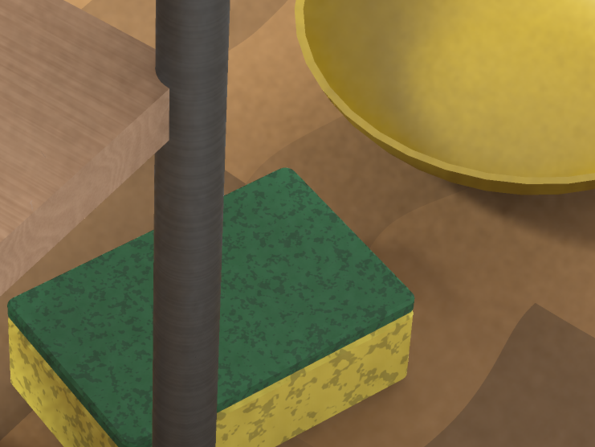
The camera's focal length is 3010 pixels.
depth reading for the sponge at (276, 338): 917 millimeters
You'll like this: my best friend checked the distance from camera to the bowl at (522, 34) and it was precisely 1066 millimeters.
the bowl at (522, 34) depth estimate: 1066 millimeters
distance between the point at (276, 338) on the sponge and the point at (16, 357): 83 millimeters
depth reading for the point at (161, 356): 805 millimeters
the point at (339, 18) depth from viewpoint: 1045 millimeters
